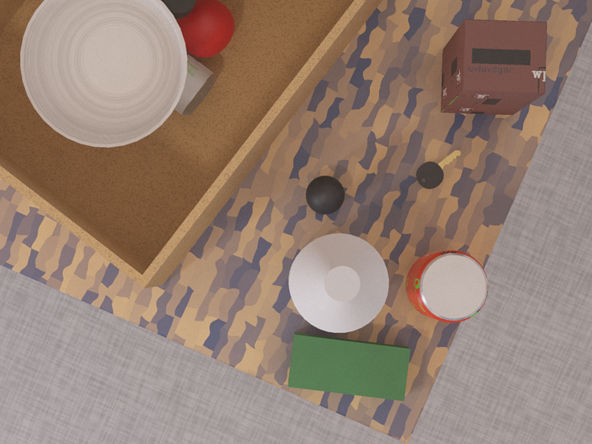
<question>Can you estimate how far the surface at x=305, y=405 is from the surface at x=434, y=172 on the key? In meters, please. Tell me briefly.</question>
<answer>Around 0.74 meters.</answer>
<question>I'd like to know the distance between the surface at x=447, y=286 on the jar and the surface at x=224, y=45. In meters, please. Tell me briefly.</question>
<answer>0.34 meters</answer>
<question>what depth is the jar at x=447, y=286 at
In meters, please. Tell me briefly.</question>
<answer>Approximately 1.51 meters.</answer>
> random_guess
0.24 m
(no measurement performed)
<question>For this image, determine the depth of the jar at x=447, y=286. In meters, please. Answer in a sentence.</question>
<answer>It's roughly 1.51 meters from the lens.</answer>
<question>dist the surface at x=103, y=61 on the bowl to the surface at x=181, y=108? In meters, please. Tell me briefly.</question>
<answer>Estimated: 0.12 meters.</answer>
